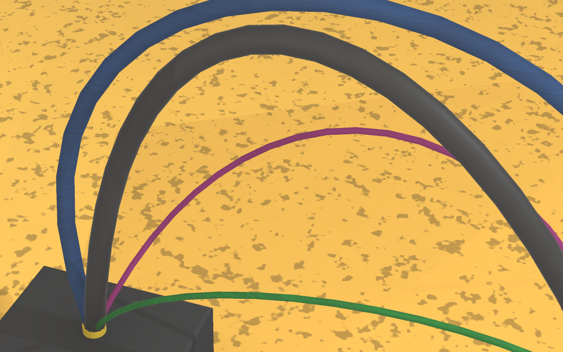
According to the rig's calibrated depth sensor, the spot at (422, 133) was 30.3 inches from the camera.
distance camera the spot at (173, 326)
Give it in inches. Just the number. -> 21.2
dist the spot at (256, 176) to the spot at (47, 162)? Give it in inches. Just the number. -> 5.6
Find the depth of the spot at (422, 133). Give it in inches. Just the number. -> 30.3
